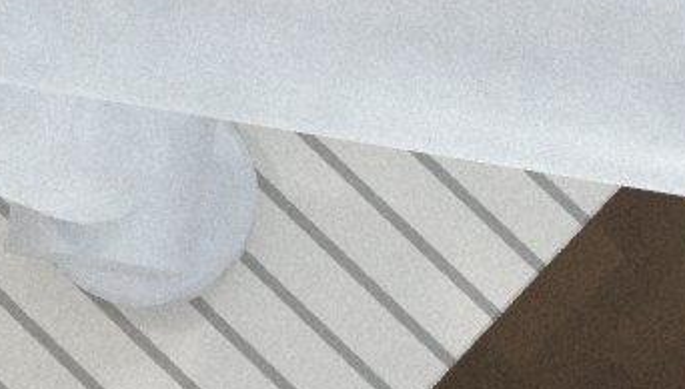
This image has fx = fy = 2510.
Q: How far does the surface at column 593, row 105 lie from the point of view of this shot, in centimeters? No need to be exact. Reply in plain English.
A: That's 73cm.
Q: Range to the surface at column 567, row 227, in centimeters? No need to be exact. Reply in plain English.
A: 145cm, roughly.
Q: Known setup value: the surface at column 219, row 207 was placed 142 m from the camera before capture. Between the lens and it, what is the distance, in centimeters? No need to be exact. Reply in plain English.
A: Roughly 142cm. The 142 m figure must have the wrong number or unit.
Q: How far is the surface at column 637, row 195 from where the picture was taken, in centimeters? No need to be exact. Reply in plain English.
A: Close to 208cm.
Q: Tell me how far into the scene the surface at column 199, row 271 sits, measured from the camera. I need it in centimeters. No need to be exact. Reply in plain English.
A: About 142cm from the camera.
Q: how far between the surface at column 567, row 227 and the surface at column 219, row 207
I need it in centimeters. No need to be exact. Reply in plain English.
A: I get 20cm.
